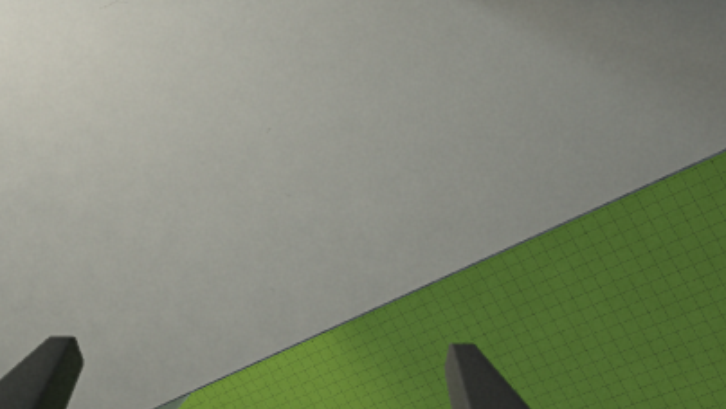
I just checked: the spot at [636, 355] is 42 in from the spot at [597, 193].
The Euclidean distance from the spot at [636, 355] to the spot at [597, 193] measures 42 in.
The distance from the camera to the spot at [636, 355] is 48.2 in.
